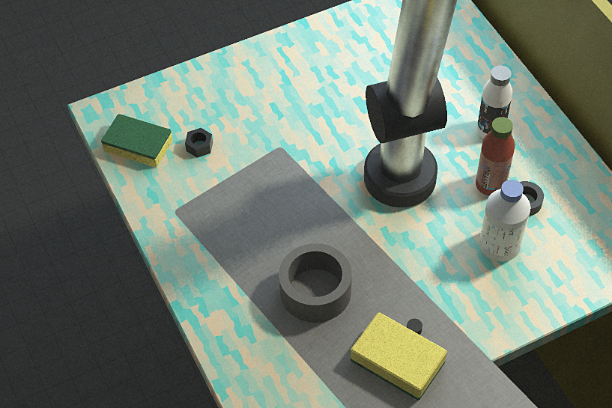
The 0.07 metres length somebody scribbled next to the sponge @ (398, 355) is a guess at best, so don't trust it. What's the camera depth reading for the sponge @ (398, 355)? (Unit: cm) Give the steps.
Physical size ≈ 11.6 cm
Opposite edges: (362, 334), (435, 377)
Size in the image = √((435 - 362)² + (377 - 334)²) = 85 px
Focal length ≈ 1130 px
Distance = focal length · physical size / size in the image = 1130 · 11.6 / 85 = 154.2 cm
